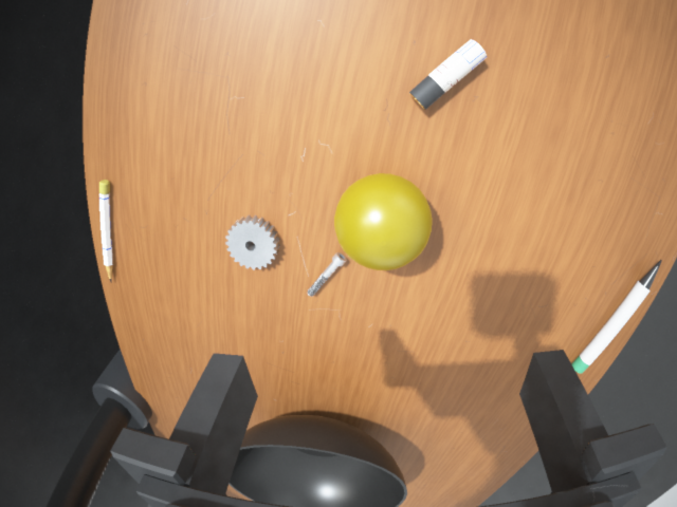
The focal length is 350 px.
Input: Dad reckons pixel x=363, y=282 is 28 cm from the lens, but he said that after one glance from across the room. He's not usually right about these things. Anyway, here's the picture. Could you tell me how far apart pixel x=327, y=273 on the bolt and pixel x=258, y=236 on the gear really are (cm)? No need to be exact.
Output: 5
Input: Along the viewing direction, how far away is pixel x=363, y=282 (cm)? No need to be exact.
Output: 25
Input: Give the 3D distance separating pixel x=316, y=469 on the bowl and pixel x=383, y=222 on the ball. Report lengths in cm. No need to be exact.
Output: 36
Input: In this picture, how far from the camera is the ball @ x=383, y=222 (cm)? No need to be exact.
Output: 17
